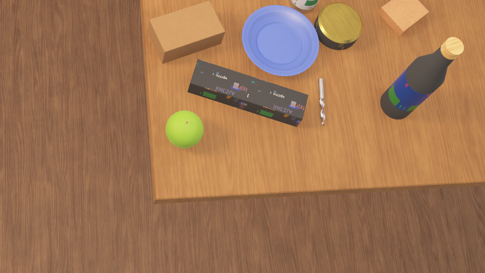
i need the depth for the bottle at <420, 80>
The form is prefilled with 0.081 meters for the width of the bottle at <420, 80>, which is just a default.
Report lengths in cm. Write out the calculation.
Actual span ~ 5.8 cm
Endpoints: (410, 64), (435, 90)
Apparent span = sqrt((435 - 410)**2 + (90 - 64)**2) = 36 px
Focal length ~ 710 px
Depth = focal length * actual span / apparent span = 710 * 5.8 / 36 = 114.4 cm
